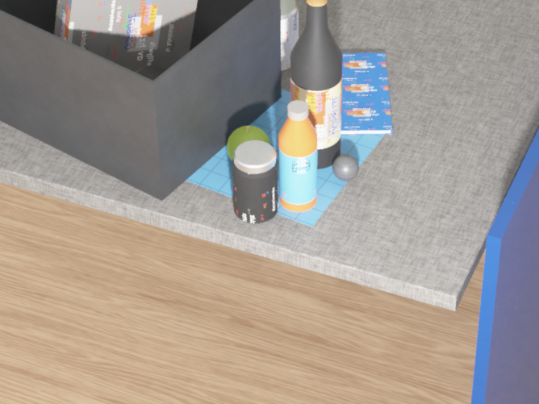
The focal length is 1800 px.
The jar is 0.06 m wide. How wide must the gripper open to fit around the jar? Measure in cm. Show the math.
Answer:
Physical size = 6.0 cm (as stated)
So the width is 6.0 cm.
